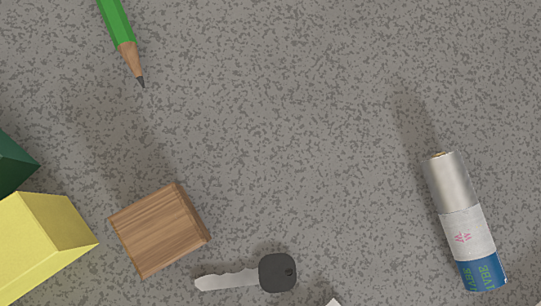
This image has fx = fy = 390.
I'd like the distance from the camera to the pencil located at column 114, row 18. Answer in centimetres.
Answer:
I'd estimate 19.7 centimeters.
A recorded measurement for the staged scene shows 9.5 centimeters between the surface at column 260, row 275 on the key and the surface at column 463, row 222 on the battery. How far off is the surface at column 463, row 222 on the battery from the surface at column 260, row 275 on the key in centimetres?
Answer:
Using the given value, 9.5 centimeters.
